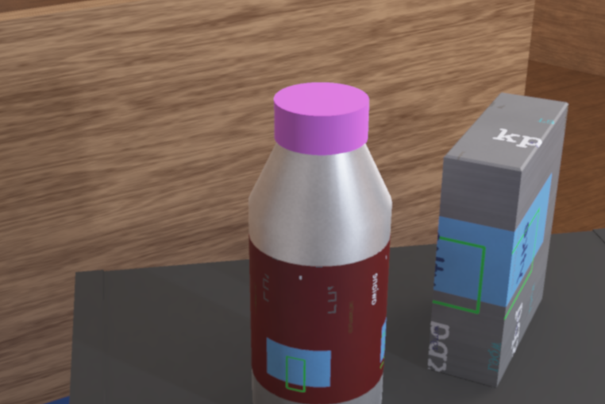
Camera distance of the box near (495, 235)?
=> 34.6cm
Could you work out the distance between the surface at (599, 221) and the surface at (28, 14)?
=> 203.3cm
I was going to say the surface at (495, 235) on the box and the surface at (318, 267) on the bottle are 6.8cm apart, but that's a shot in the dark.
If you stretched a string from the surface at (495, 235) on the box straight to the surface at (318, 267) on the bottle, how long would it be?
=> 7cm
